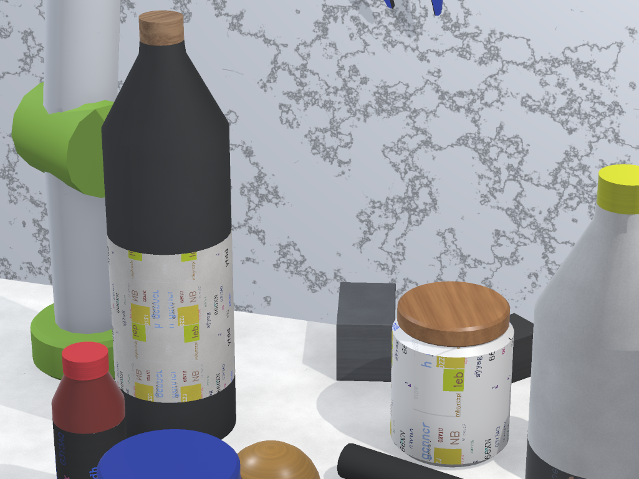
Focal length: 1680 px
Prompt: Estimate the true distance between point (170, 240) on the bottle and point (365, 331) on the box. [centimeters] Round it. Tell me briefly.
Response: Straight-line distance, point (170, 240) on the bottle to point (365, 331) on the box: 21 centimeters.

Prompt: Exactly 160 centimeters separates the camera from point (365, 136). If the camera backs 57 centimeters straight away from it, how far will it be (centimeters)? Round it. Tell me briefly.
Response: That would be 217 centimeters.

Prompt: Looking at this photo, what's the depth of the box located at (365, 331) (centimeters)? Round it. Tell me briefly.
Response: The camera sees the box located at (365, 331) at a depth of 133 centimeters.

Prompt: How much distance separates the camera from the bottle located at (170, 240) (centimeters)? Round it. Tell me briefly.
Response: Measured from the camera, the bottle located at (170, 240) is 118 centimeters away.

